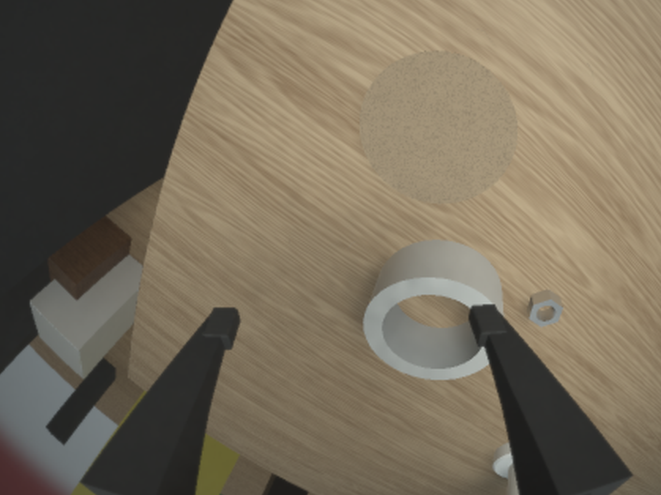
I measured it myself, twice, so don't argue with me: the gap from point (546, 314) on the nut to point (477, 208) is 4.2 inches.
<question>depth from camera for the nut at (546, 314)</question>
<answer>about 9.9 inches</answer>
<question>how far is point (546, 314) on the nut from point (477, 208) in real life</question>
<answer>4.2 inches</answer>
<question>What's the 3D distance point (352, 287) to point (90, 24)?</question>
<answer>about 21.3 inches</answer>
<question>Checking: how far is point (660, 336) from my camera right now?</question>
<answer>about 8.9 inches</answer>
